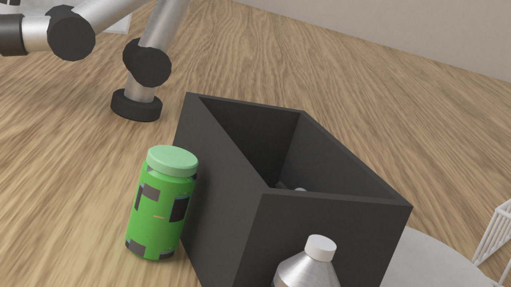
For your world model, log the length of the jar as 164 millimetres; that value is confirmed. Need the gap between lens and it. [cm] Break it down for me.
Actual size ≈ 16.4 cm (given)
Edge pixels: (147, 260), (175, 146)
Size in pixels = √((175 - 147)² + (260 - 146)²) = 117 px
Focal length ≈ 600 px
Depth = focal length · actual size / size in pixels = 600 · 16.4 / 117 = 84.1 cm
